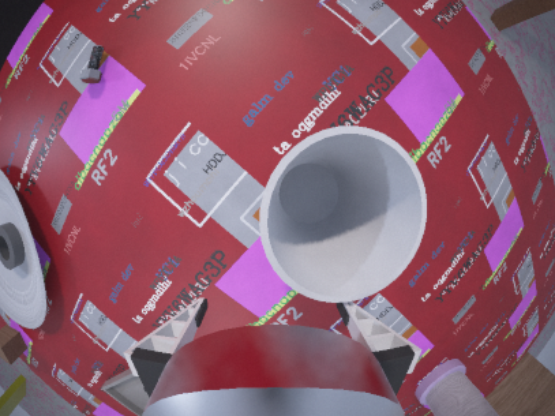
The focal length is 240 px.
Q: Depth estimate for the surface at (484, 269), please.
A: Approximately 8.6 in.
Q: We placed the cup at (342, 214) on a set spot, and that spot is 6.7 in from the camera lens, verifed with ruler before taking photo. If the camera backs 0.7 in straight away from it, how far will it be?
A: 7.4 in.
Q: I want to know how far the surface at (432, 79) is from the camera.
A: Approximately 6.9 in.
